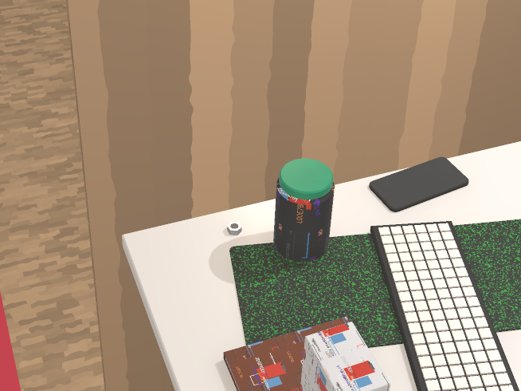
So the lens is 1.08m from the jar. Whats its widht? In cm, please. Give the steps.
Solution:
Distance ≈ 108.0 cm, as given
Opposite edges: (275, 208), (331, 212)
Apparent span = sqrt((331 - 275)^2 + (212 - 208)^2) = 56 px
Focal length ≈ 930 px
Physical span = distance * apparent span / focal length = 108.0 * 56 / 930 = 6.5 cm
